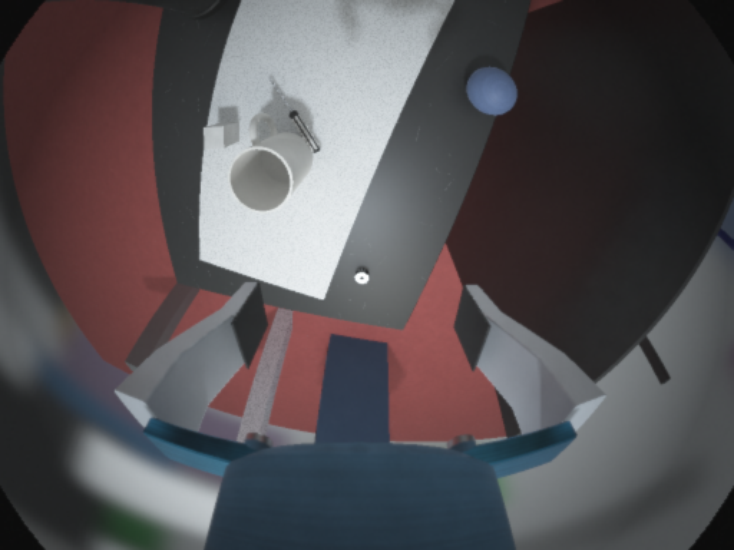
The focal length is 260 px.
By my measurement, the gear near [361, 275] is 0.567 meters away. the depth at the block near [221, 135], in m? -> 0.34
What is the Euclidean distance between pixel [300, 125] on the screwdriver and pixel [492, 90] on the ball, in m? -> 0.302
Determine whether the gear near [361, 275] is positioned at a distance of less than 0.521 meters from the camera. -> No
